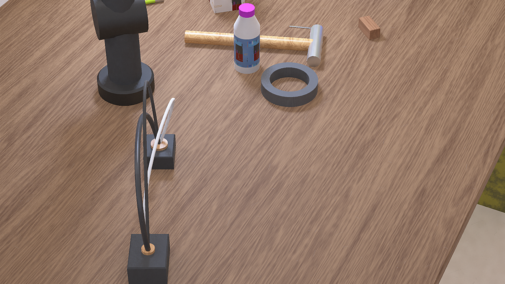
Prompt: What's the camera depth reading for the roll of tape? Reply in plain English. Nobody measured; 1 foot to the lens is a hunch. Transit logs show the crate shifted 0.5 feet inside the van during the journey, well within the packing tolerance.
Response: Estimated at 6.3 feet.

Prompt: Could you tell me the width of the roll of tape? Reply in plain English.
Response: I'd estimate 0.4 feet.

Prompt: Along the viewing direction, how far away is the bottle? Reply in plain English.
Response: Roughly 6.5 feet.

